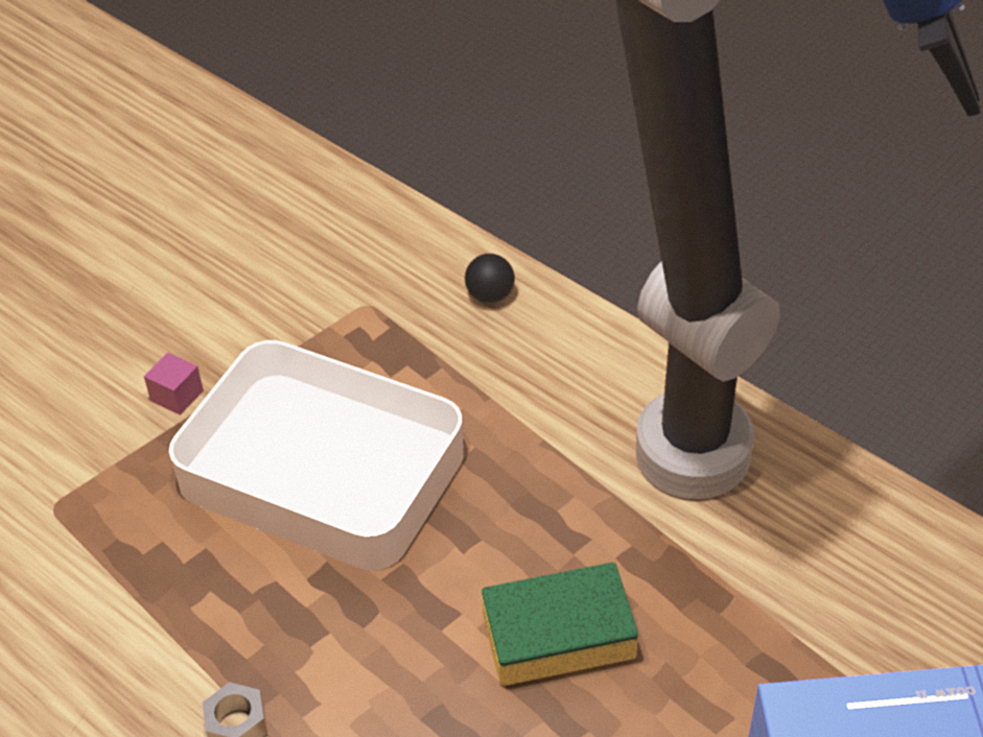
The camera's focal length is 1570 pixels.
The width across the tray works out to 0.201 metres.
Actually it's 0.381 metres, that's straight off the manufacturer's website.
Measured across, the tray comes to 0.381 metres.
